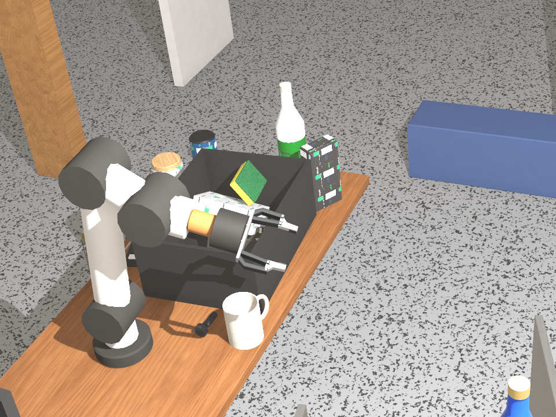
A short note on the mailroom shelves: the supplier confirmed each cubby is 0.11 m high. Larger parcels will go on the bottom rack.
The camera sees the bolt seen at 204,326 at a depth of 2.07 m.
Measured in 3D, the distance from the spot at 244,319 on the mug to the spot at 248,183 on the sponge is 0.41 m.
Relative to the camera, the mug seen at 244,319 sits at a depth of 1.99 m.
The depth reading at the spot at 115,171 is 1.76 m.
